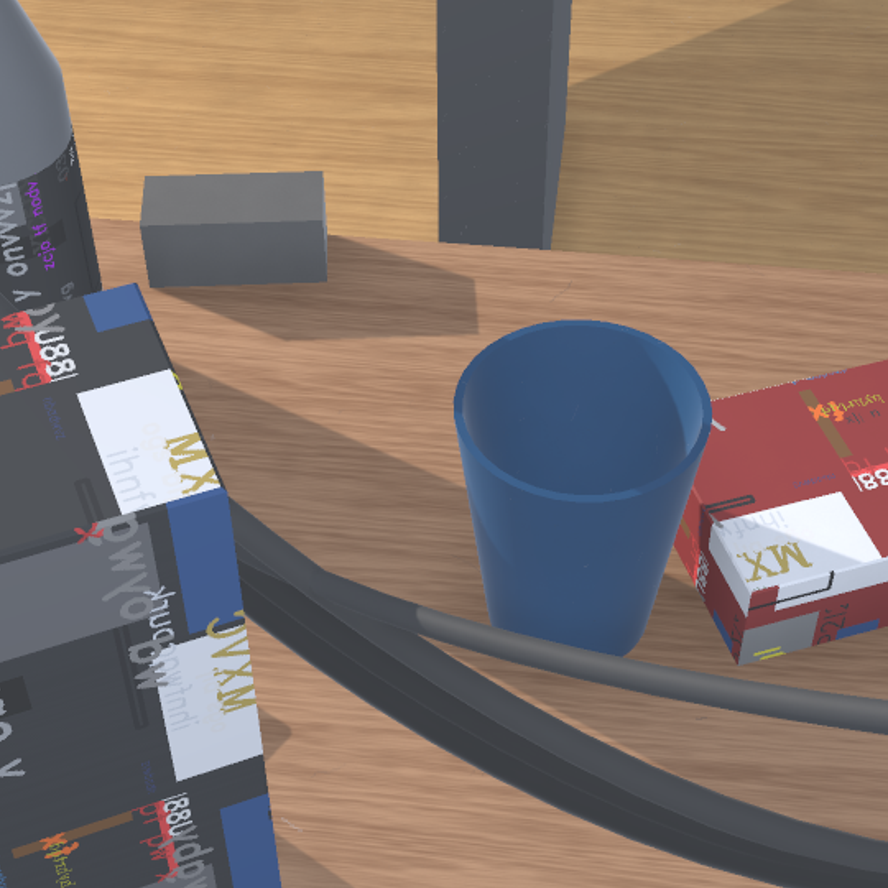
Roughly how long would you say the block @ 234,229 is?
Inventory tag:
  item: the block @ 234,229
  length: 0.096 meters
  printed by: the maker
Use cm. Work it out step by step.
Actual size ≈ 9.6 cm (from the question)
No estimate is needed, so the answer is 9.6 cm.
